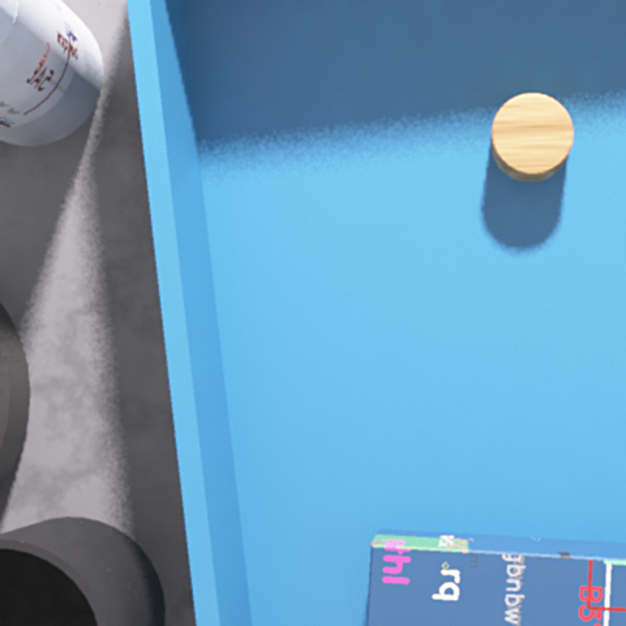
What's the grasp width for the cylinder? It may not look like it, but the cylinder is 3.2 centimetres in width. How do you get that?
Physical size = 3.2 cm (given)
So the width is 3.2 cm.
